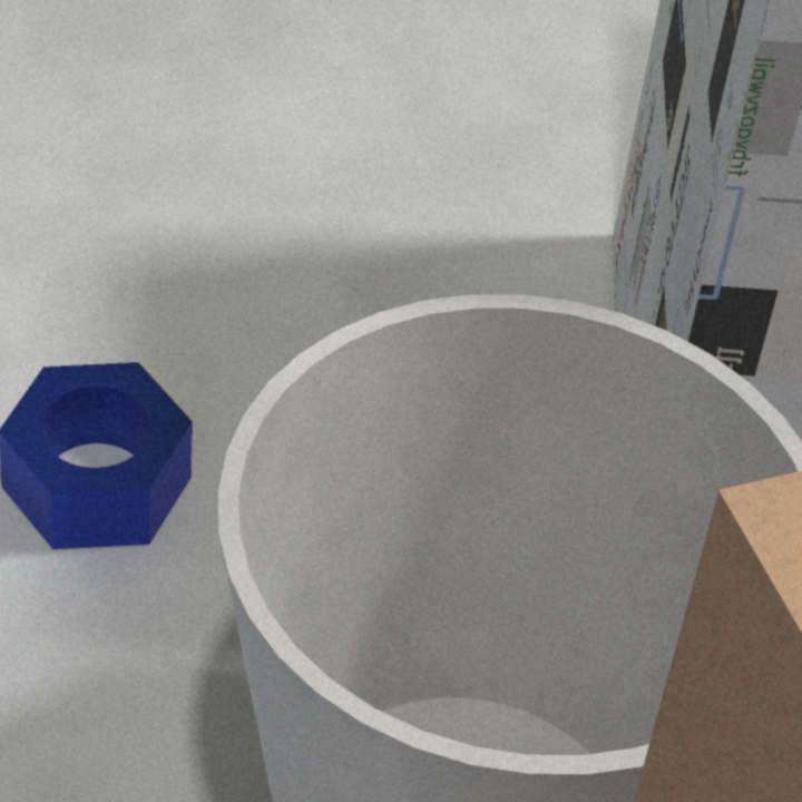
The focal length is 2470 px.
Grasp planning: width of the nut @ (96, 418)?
Approx. 3.6 cm
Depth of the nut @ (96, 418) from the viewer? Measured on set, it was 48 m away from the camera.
That 48 m doesn't fit this picture. I'd estimate 48.2 cm.
